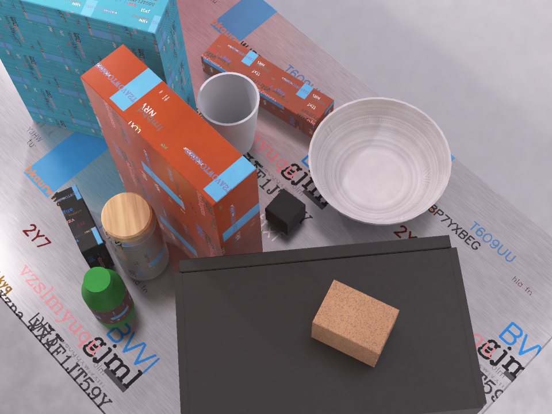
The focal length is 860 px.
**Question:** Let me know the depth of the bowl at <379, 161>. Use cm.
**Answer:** 112 cm

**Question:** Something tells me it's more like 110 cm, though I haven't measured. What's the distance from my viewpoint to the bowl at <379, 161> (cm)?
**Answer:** 112 cm

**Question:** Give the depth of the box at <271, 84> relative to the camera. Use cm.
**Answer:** 113 cm

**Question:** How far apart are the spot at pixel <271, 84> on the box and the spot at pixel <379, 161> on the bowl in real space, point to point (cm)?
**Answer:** 17 cm

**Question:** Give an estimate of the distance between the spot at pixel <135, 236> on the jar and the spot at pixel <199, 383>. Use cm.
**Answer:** 20 cm

